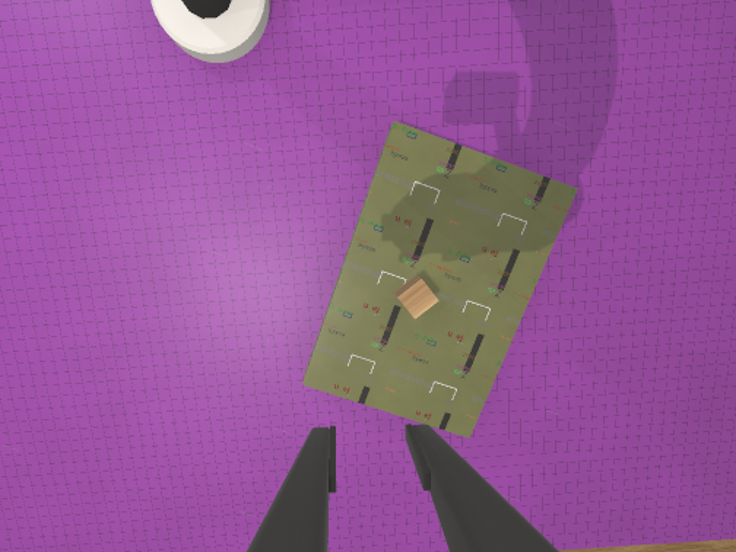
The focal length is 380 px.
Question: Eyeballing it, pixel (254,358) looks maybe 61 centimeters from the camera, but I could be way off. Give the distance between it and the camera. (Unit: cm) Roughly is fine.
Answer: The depth is 35 centimeters.

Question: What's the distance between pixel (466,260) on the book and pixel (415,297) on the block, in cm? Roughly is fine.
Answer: Roughly 6 centimeters.

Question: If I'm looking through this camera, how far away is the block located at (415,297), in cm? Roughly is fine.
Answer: Roughly 30 centimeters.

